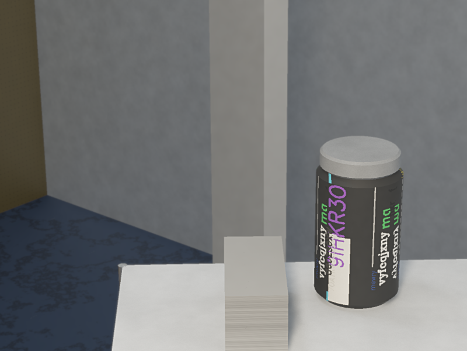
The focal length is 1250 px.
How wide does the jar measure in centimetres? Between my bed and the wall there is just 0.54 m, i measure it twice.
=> 7 cm
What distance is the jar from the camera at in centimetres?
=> 99.9 cm
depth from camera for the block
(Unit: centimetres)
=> 94.8 cm
